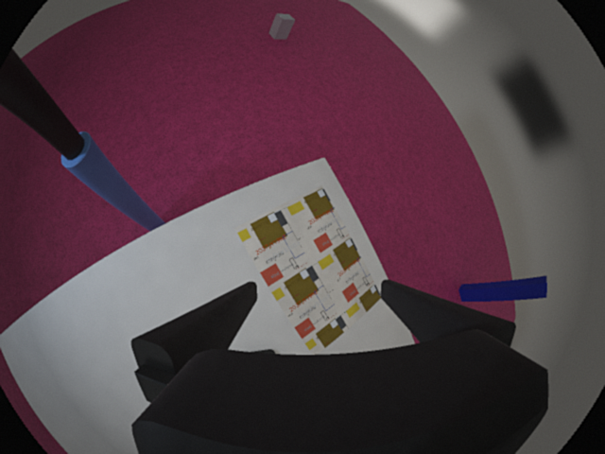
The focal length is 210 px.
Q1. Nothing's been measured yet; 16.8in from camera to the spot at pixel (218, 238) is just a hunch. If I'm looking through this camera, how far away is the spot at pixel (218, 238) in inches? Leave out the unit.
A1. 14

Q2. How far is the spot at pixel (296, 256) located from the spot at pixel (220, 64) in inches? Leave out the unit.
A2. 74.5

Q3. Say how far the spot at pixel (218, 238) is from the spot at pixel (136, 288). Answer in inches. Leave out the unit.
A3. 7.1

